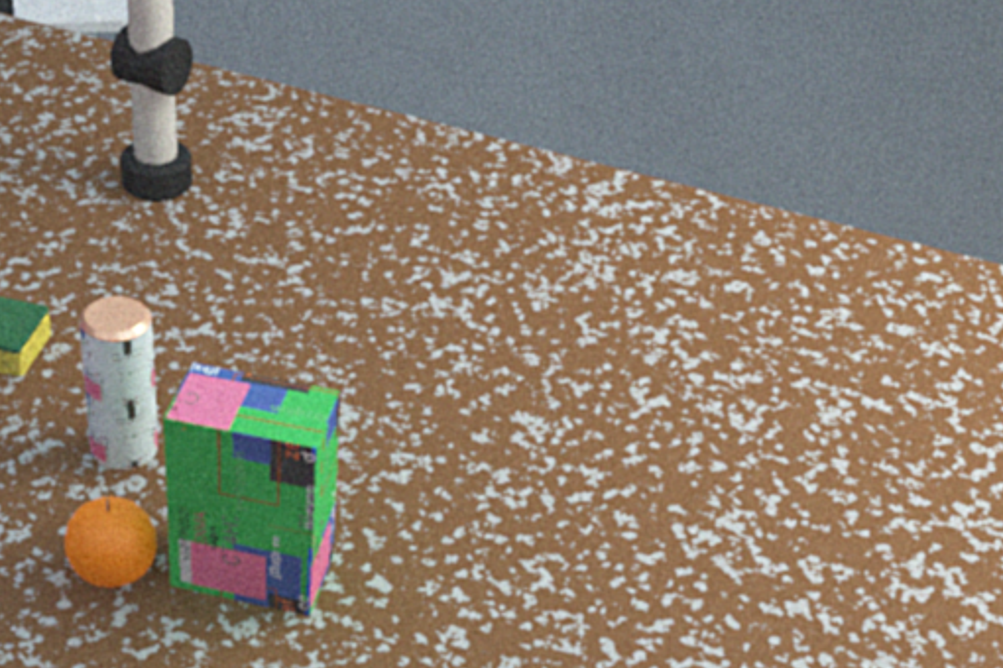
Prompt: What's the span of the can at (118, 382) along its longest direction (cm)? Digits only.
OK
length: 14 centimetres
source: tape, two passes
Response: 14

